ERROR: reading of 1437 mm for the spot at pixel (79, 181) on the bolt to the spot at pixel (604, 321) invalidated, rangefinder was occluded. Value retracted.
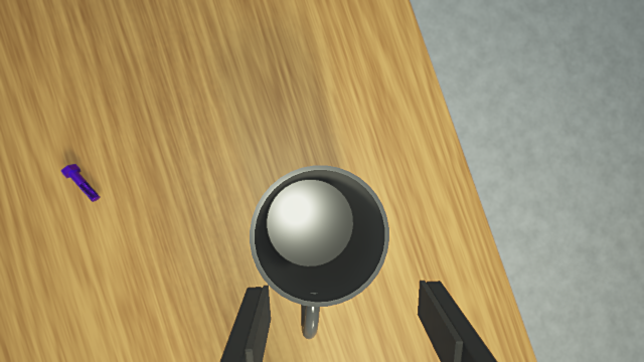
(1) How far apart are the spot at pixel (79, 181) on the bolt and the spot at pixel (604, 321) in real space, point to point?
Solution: 1785 mm
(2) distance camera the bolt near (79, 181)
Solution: 274 mm
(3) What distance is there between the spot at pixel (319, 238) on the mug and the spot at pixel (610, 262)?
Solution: 1576 mm
